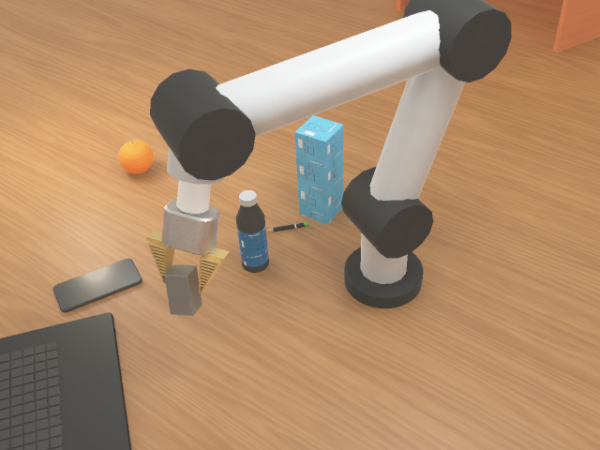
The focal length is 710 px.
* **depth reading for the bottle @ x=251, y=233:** 49.6 inches
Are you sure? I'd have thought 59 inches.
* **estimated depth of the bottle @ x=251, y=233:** 49.6 inches
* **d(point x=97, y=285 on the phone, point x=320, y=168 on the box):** 18.2 inches
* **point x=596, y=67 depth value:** 72.1 inches
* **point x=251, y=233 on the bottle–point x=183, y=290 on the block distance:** 9.5 inches
